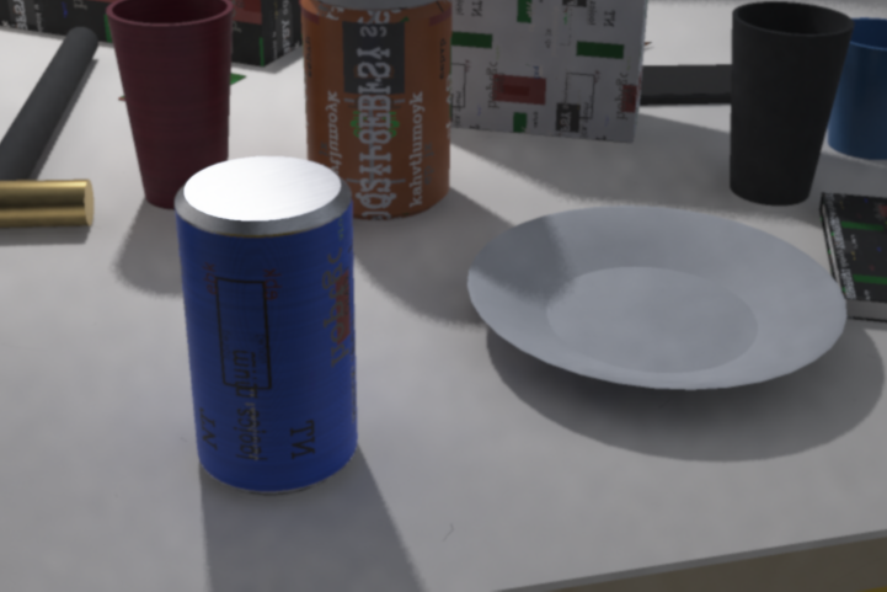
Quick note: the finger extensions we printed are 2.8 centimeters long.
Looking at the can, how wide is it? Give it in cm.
6.4
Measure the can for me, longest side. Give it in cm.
13.2
